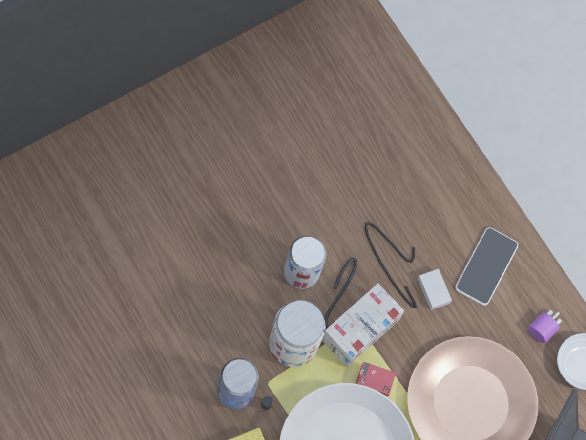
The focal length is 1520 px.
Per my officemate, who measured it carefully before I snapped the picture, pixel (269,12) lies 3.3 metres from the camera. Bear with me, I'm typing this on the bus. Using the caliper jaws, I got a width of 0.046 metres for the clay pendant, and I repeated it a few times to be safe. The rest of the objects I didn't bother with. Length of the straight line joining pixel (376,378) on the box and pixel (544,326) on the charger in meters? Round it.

about 0.4 metres

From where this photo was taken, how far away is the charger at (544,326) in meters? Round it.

about 3.1 metres

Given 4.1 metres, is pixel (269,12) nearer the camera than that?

yes

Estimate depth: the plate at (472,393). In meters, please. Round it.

about 3.1 metres

